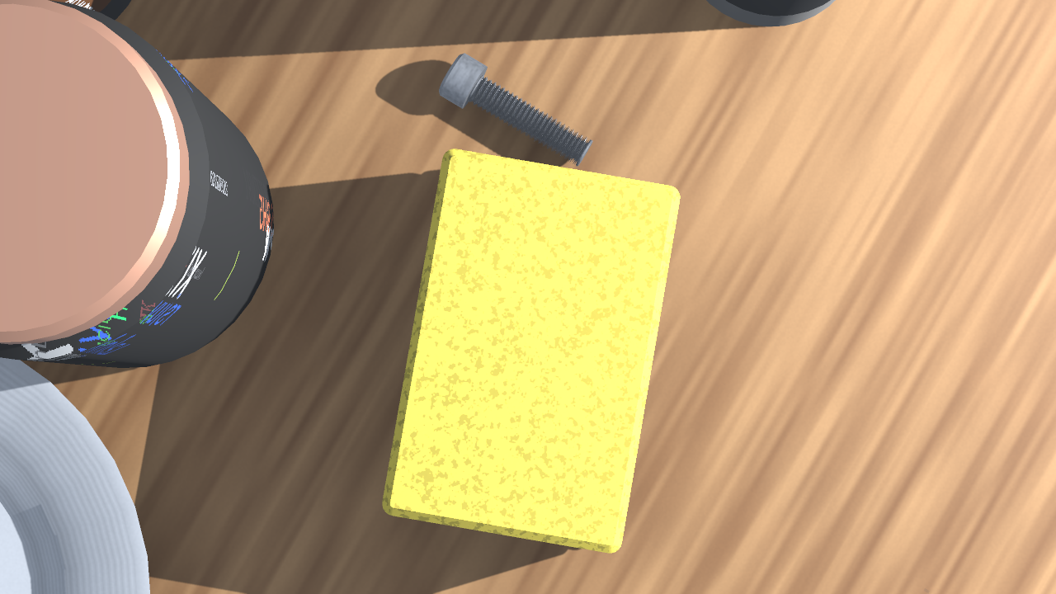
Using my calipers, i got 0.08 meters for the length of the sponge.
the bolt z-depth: 0.47 meters
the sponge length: 0.08 meters
